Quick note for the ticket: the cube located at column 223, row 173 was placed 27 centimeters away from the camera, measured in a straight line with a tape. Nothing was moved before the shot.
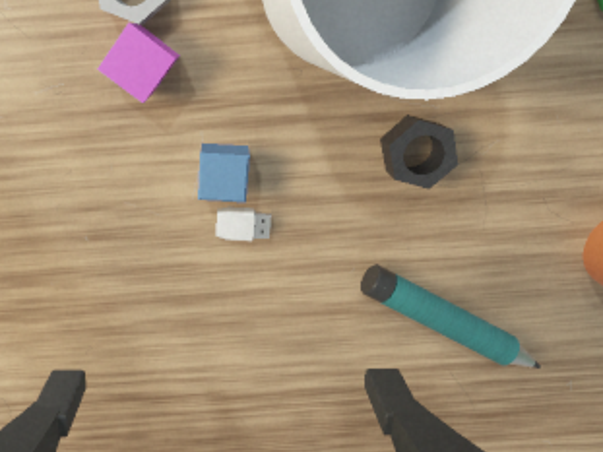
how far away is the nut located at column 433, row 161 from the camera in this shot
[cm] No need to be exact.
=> 30 centimeters
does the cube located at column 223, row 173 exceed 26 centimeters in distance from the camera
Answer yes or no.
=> Yes
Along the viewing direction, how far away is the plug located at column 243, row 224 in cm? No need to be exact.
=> 30 centimeters
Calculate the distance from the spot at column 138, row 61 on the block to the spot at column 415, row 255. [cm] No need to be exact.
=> 20 centimeters
